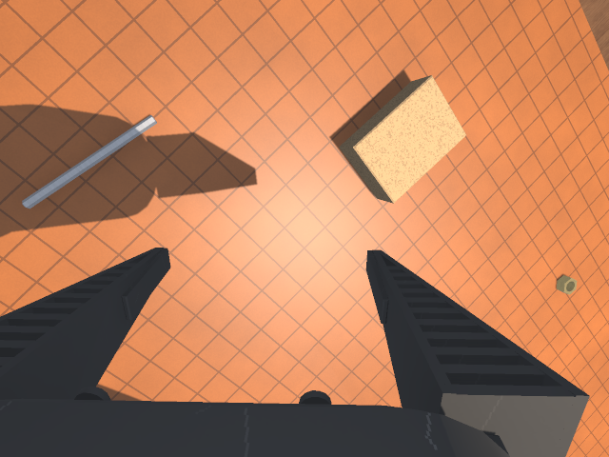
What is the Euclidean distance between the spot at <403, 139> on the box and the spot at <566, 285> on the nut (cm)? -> 20 cm
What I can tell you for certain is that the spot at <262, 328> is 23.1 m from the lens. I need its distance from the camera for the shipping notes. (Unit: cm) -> I think there's been a mix-up: it looks like 23.1 cm, not 23.1 m.
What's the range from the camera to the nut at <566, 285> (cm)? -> 29.2 cm
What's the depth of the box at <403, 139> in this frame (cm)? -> 20.7 cm
